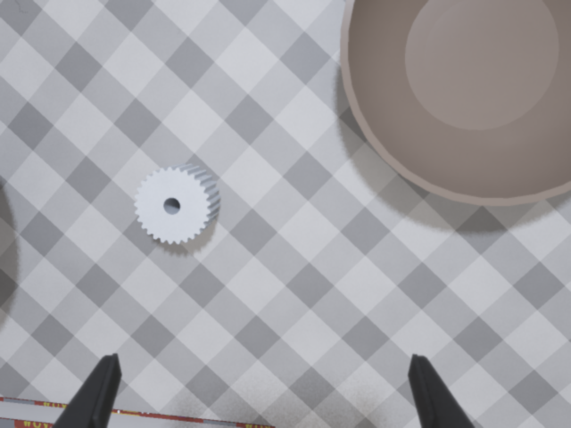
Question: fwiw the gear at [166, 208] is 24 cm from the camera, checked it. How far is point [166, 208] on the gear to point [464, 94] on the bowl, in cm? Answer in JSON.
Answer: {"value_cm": 14}

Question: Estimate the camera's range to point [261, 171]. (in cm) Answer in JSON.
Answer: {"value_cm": 25.3}

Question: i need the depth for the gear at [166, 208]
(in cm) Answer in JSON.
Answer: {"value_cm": 24}

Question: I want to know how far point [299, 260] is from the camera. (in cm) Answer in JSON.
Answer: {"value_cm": 25.9}

